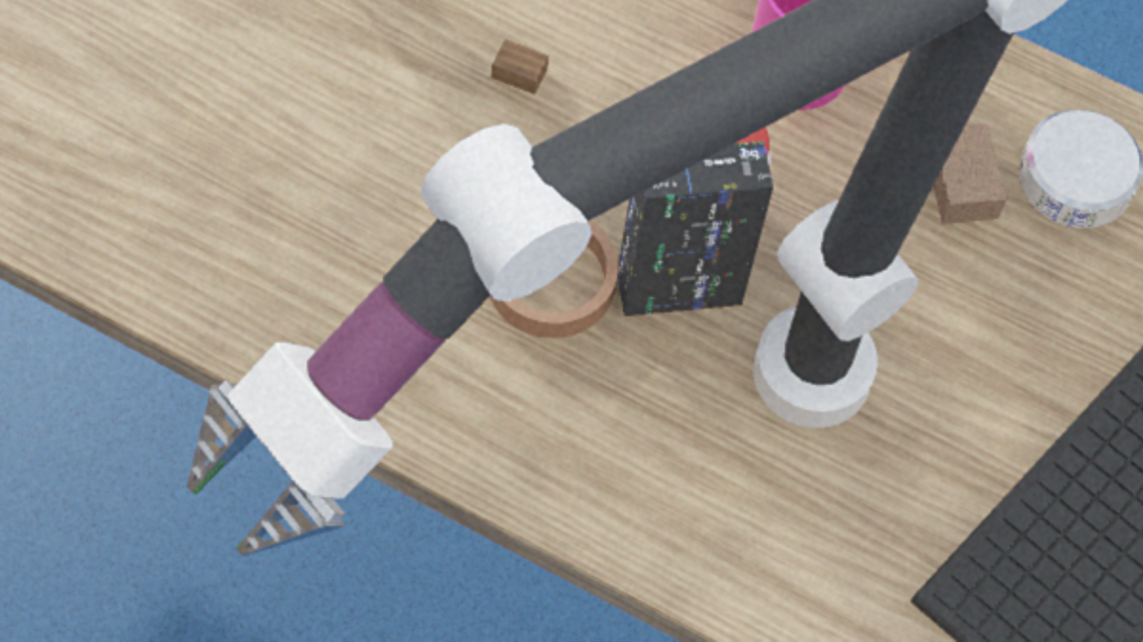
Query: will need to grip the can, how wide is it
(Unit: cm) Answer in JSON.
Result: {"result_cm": 8}
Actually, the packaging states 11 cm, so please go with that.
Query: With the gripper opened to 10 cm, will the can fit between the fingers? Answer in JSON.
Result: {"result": false}
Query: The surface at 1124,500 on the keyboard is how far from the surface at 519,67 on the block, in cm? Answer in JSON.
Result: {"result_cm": 70}
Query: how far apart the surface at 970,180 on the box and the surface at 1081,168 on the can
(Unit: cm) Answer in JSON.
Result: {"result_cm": 11}
